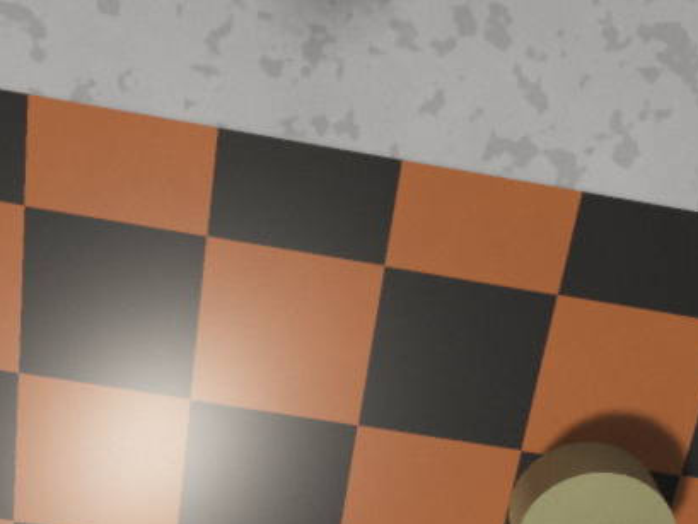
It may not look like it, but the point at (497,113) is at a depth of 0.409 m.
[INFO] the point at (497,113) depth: 0.409 m
